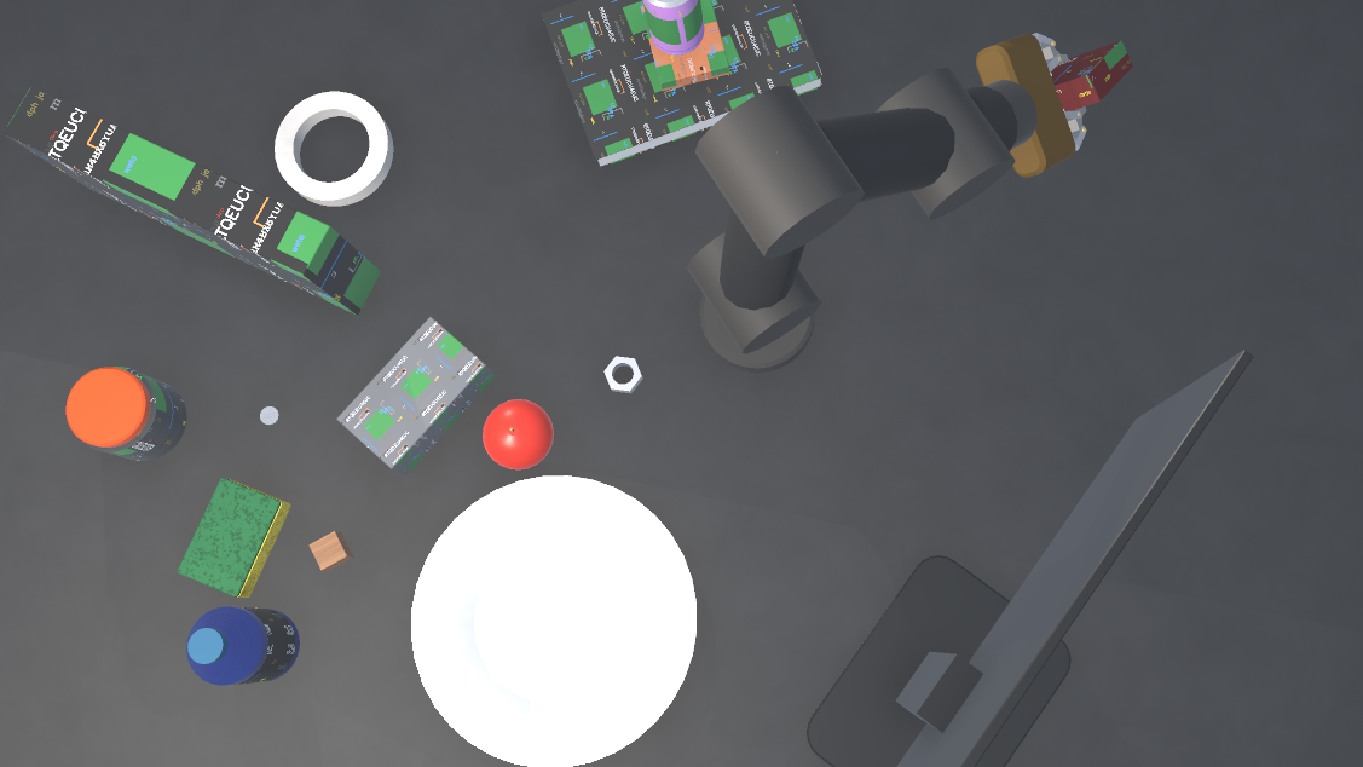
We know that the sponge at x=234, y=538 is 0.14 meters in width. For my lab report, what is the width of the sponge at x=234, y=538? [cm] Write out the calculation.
Physical size: about 14.0 cm (your figure)
No estimate is needed, so the answer is 14.0 cm.
